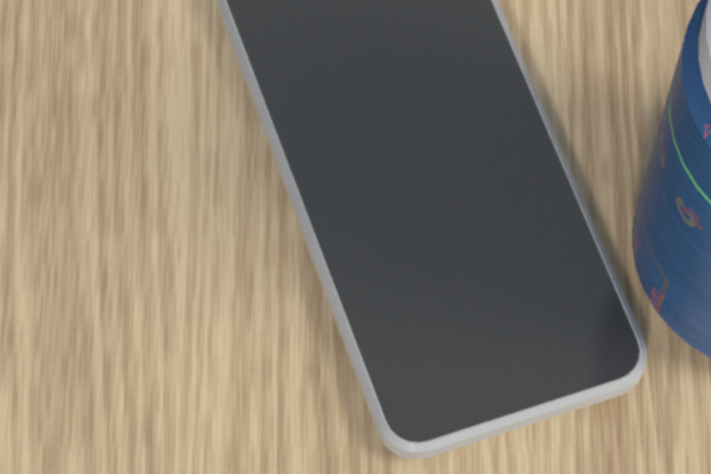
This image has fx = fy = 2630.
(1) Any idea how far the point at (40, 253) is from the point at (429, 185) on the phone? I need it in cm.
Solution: About 10.1 centimetres
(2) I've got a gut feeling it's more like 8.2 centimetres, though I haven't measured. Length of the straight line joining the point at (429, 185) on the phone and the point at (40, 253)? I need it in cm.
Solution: About 10.1 centimetres
